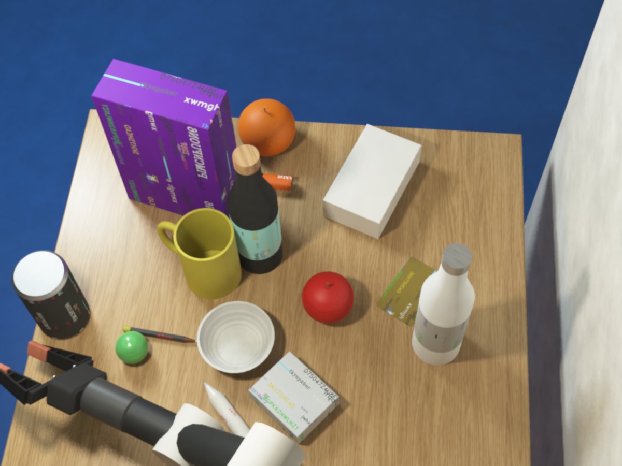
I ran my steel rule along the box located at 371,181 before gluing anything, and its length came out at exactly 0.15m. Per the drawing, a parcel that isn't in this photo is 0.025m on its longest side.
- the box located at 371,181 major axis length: 0.15m.
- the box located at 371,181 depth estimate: 1.3m.
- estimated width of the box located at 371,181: 0.09m.
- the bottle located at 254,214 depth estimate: 1.15m.
